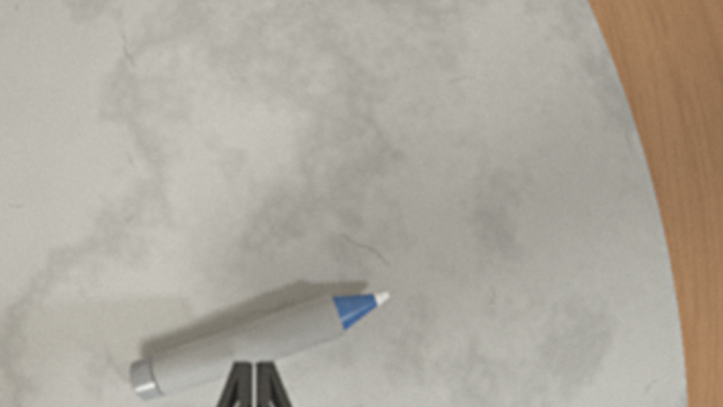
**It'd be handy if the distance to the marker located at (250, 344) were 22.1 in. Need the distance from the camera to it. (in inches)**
Approx. 6.1 in

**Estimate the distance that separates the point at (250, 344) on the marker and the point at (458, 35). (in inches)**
Approx. 5.3 in

